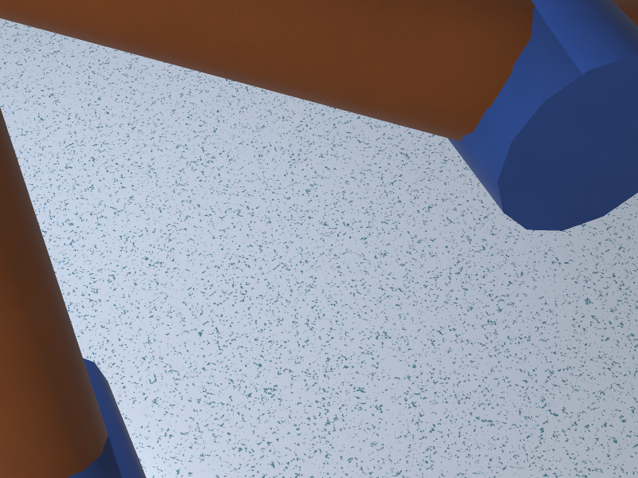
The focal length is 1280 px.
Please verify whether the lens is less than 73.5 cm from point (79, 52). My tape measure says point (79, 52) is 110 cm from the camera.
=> no
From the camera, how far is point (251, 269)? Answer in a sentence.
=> Measured from the camera, point (251, 269) is 92.6 cm away.
